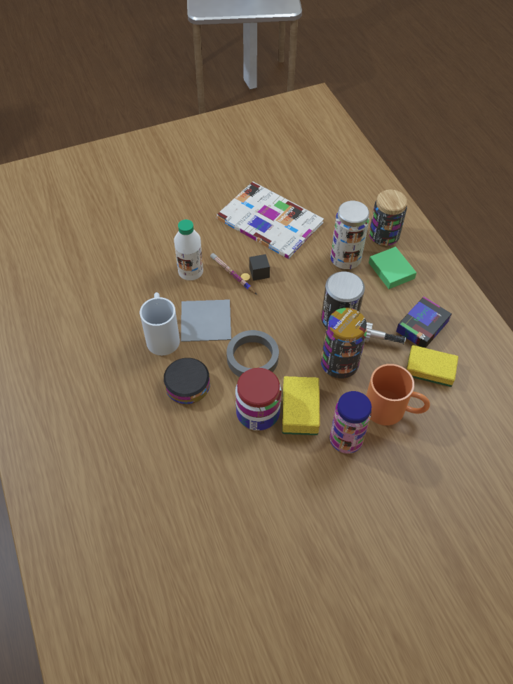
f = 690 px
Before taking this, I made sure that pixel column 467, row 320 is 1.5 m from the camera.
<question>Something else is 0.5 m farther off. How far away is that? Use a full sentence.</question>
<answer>That would be 2 m.</answer>
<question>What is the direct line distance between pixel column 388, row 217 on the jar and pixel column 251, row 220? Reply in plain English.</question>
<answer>Straight-line distance, pixel column 388, row 217 on the jar to pixel column 251, row 220: 0.33 m.</answer>
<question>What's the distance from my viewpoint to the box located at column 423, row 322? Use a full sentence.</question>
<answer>The range from the camera to the box located at column 423, row 322 is 1.46 m.</answer>
